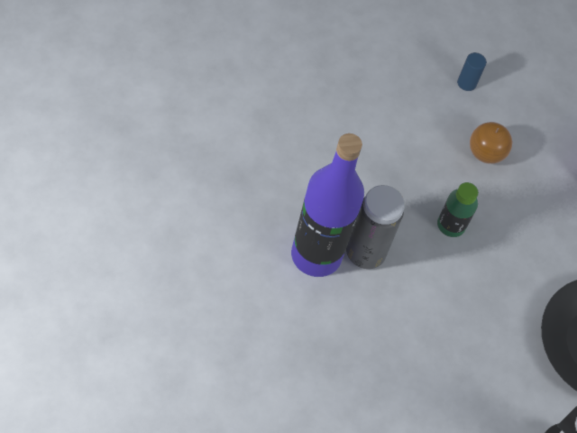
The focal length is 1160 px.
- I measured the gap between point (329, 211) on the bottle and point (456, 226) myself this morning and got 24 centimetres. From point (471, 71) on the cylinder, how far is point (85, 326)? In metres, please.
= 0.63
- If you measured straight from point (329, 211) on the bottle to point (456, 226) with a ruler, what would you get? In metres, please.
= 0.24
